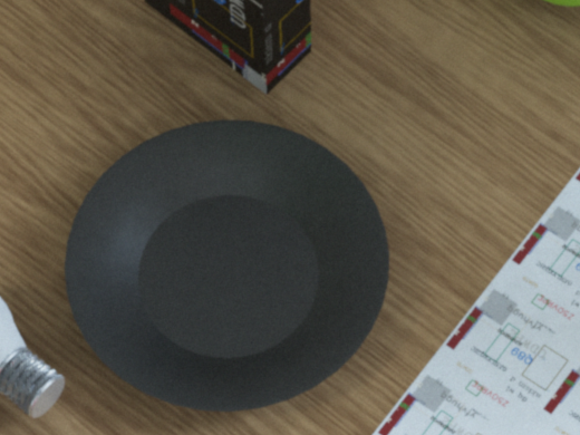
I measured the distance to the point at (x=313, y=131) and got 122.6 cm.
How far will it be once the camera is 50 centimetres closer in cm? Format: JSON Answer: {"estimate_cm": 72.6}
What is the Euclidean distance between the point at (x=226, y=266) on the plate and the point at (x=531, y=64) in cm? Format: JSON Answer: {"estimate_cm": 20.6}
